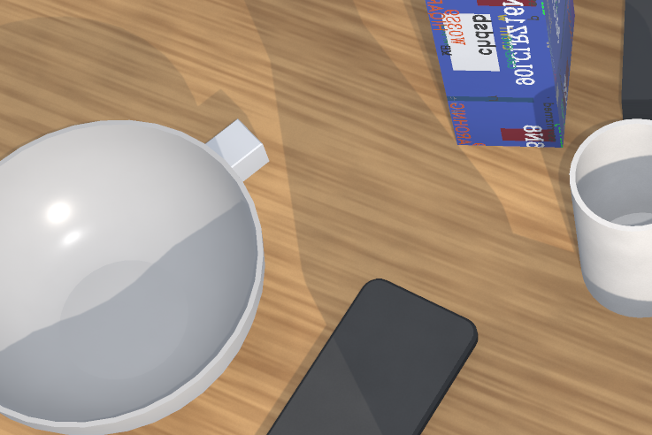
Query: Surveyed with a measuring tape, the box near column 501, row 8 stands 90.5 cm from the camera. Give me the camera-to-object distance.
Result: 90.5 cm.
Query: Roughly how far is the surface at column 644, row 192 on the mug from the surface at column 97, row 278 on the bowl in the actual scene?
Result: I get 26.9 cm.
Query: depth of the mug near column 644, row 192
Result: Depth: 95.9 cm.
